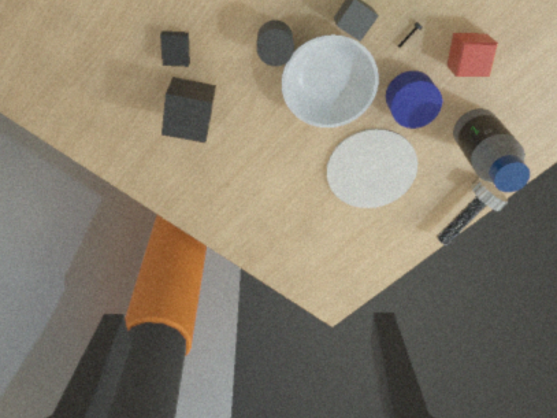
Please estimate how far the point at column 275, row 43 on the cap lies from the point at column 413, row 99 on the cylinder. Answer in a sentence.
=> It's about 13.5 centimeters.
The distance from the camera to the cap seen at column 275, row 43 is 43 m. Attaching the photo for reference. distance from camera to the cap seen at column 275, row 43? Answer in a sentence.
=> It looks closer to 42.8 centimeters, so I'd double-check that 43 m.
